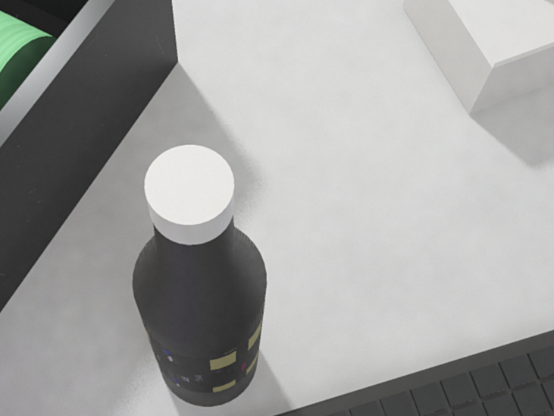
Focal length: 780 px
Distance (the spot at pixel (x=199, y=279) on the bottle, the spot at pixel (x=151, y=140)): 10 inches.
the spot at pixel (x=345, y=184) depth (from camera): 21 inches.
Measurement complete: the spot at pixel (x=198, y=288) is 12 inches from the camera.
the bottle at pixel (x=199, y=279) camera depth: 12 inches.
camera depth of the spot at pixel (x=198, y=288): 12 inches.
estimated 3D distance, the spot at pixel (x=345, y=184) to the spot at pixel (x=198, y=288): 9 inches.
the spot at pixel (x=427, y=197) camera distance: 21 inches.
